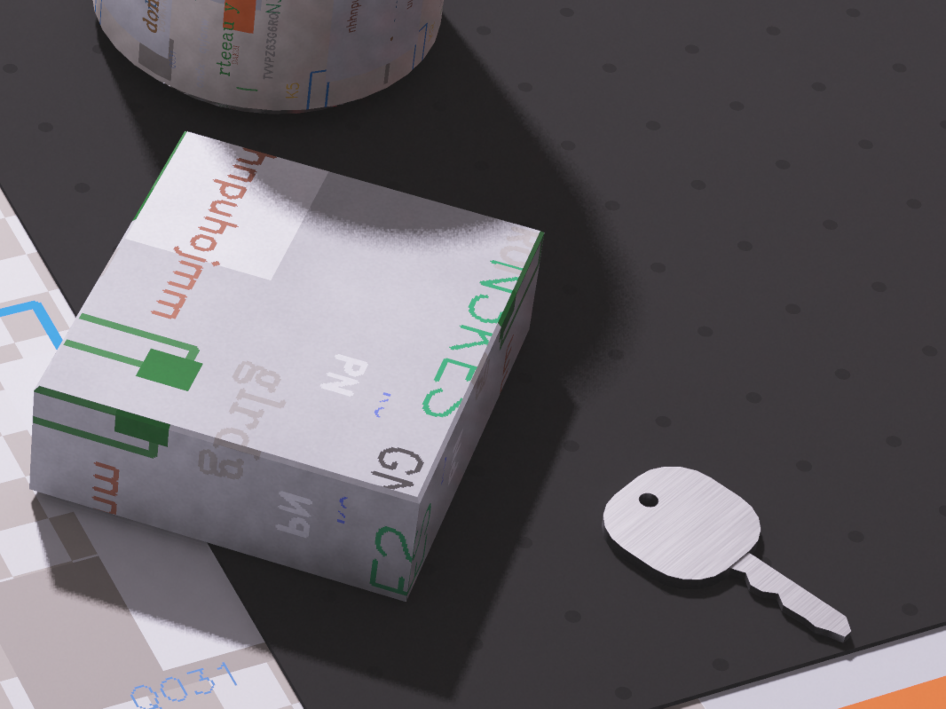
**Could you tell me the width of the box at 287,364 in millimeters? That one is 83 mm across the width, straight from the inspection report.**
83 mm

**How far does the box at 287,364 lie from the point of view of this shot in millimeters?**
Approx. 772 mm

